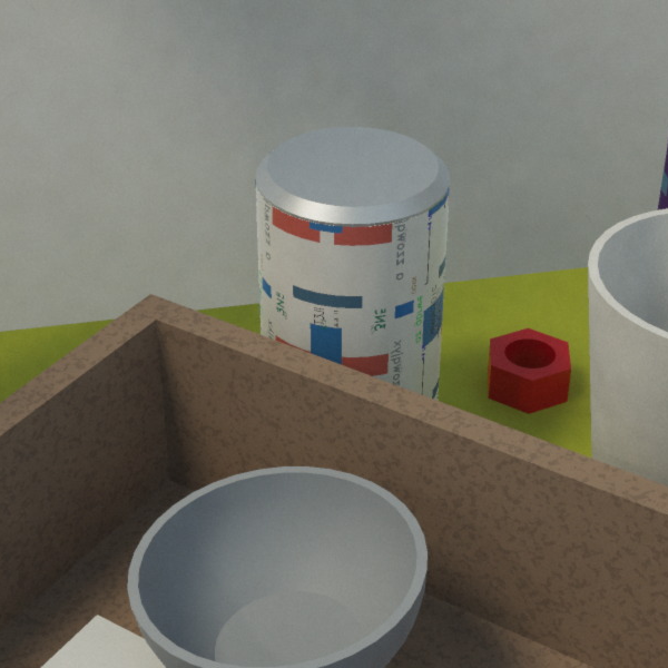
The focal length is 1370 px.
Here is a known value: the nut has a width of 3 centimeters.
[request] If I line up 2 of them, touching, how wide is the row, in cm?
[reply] 6
